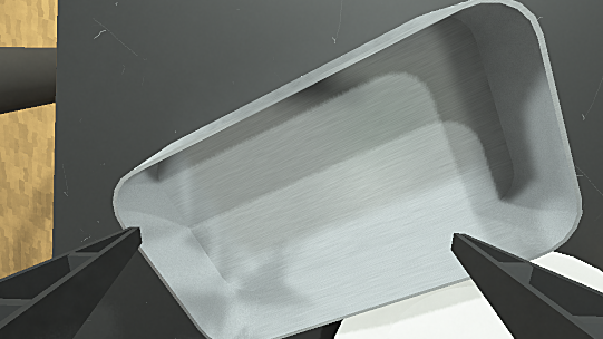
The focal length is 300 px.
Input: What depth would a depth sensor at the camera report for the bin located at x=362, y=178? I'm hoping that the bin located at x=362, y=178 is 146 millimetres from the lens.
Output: 254 millimetres
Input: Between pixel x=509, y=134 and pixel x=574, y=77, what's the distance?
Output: 58 millimetres
